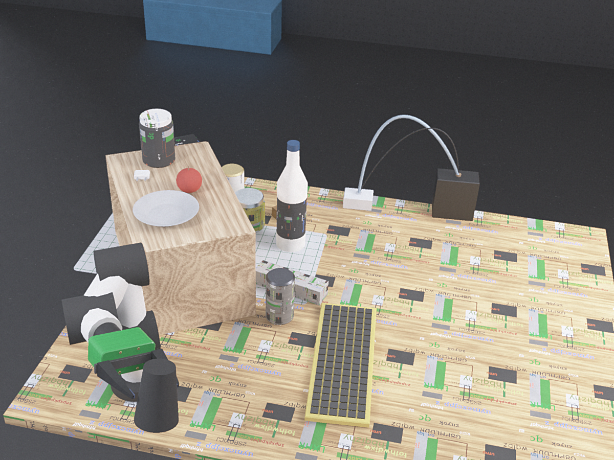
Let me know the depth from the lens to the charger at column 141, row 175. Around 1.89 metres.
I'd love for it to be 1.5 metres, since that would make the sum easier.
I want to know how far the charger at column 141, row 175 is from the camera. That's 1.89 metres.
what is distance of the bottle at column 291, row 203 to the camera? Somewhere near 1.99 metres.
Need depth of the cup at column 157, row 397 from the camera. The camera is 1.28 metres from the cup at column 157, row 397.
